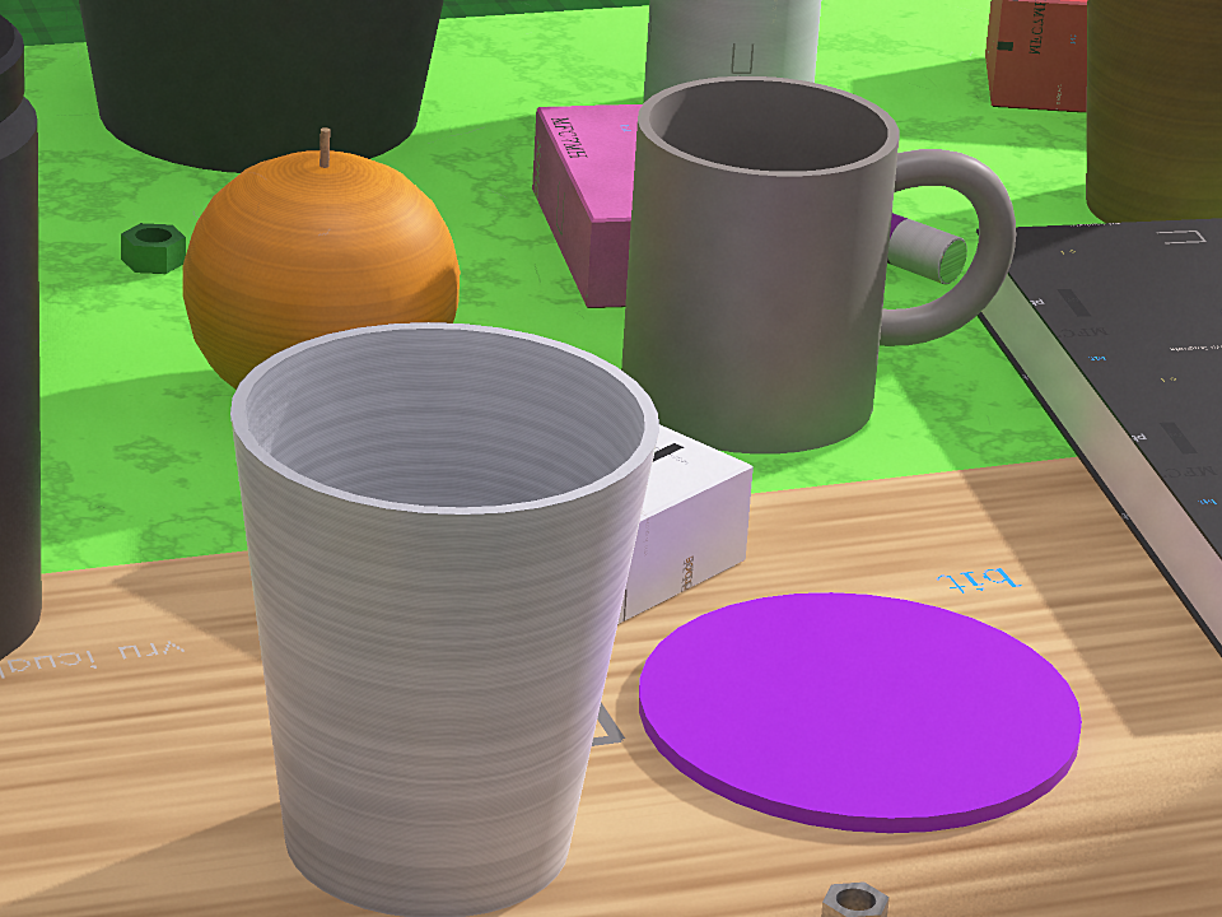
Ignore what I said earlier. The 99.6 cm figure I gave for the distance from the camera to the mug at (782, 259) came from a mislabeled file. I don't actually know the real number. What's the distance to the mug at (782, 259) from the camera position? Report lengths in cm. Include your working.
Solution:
Real size ≈ 10.4 cm
Edge pixels: (629, 256), (1003, 281)
Size in pixels = √((1003 - 629)² + (281 - 256)²) = 375 px
Focal length ≈ 4020 px
Distance from the camera = focal length × real size / size in pixels = 4020 × 10.4 / 375 = 111.5 cm
